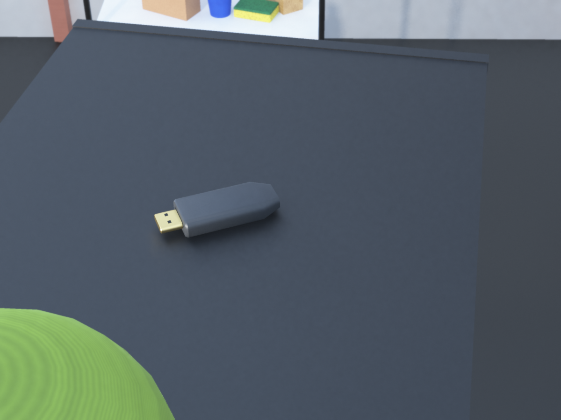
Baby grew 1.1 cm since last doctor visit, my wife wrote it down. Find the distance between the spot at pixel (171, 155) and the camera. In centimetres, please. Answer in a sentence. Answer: In camera coordinates, the spot at pixel (171, 155) has a depth of 32.3cm.
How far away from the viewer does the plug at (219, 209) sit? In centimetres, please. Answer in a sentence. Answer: In camera coordinates, the plug at (219, 209) has a depth of 29cm.
